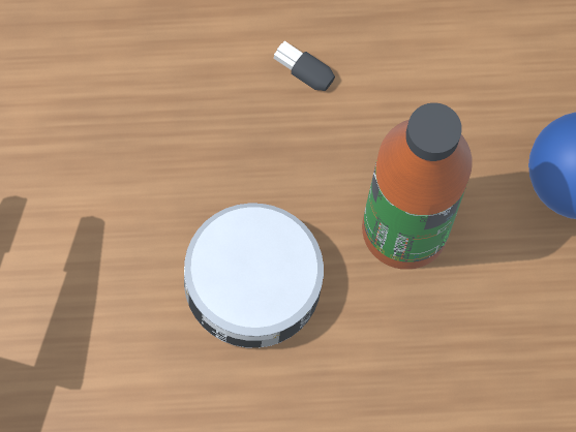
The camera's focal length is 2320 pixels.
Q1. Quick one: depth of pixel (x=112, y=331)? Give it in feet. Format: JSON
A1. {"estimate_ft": 4.7}

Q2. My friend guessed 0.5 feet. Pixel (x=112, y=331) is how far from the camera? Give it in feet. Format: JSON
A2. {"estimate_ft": 4.7}

